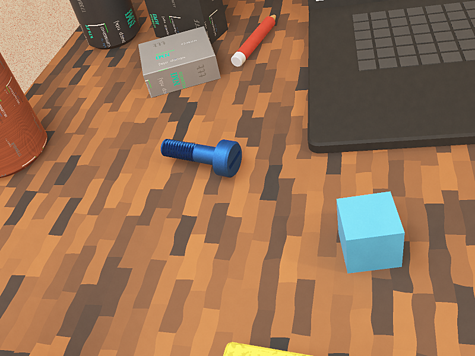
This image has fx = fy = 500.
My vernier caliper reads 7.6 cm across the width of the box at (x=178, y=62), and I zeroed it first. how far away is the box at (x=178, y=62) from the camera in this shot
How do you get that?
True size ≈ 7.6 cm (your figure)
Edge pixels: (142, 71), (214, 51)
Size in the image = √((214 - 142)² + (71 - 51)²) = 75 px
Depth = focal length · true size / size in the image = 500 · 7.6 / 75 = 50.7 cm
